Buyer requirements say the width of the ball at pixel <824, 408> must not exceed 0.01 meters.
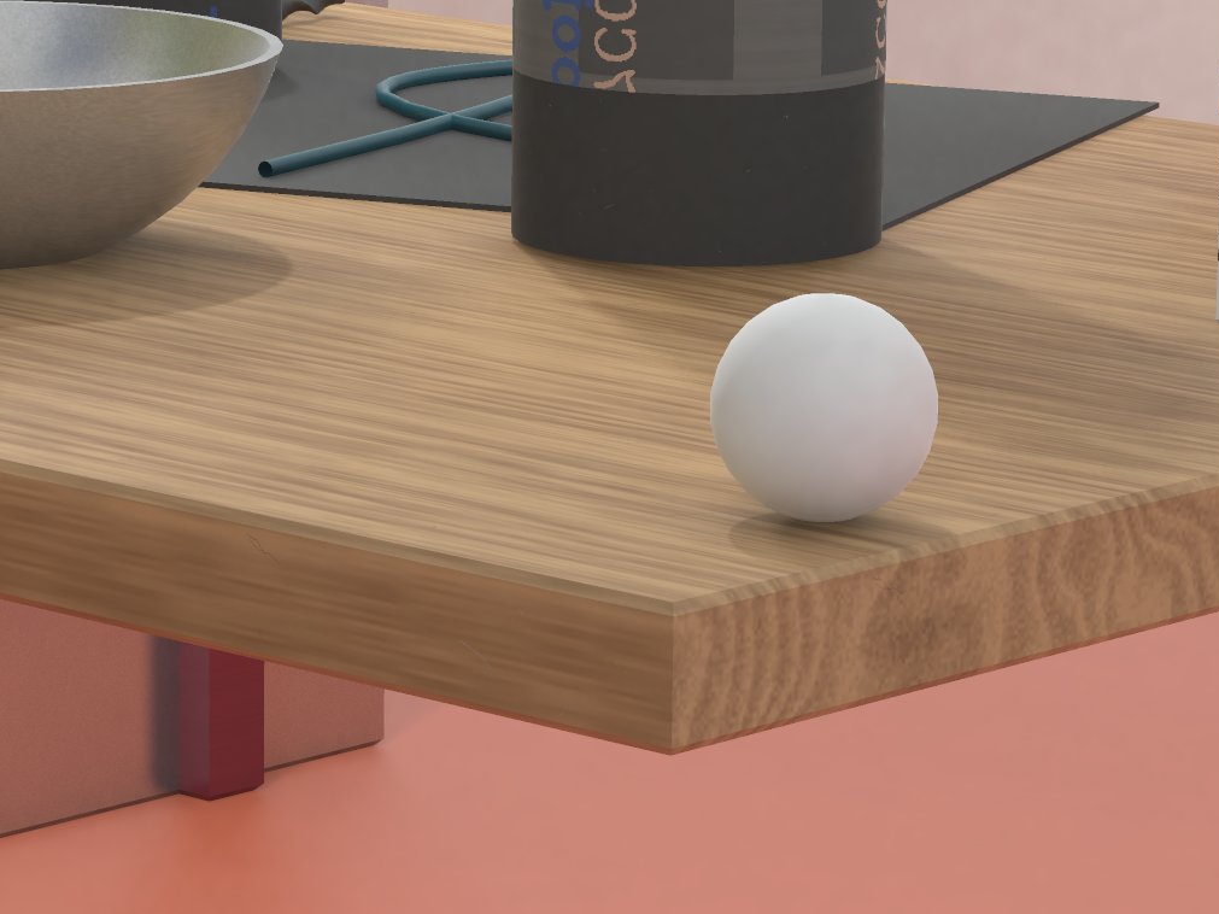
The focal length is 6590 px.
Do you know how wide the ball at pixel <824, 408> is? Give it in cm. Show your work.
Distance: about 124.5 cm
Edges: (710, 407), (937, 407)
Size in the image = 937 - 710 = 227 px
Real size = distance * size in the image / focal length = 124.5 * 227 / 6590 = 4.3 cm
